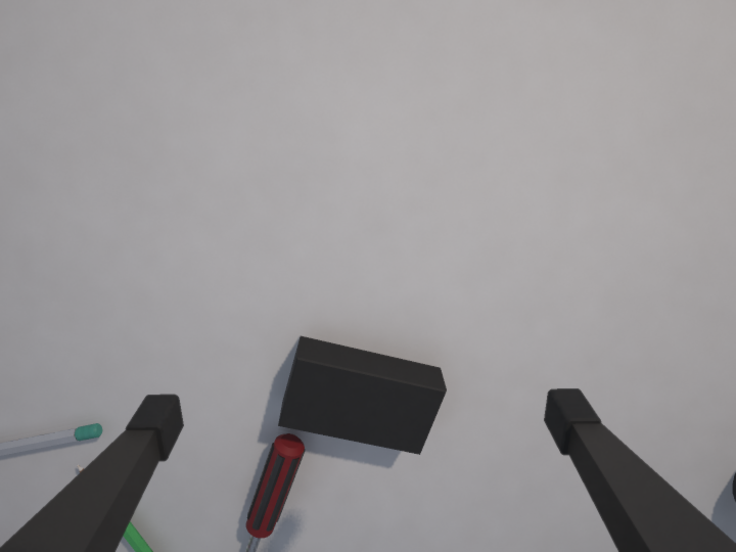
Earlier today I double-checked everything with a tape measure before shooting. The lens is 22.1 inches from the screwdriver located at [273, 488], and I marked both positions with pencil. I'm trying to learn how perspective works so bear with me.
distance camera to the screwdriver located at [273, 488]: 22.1 inches
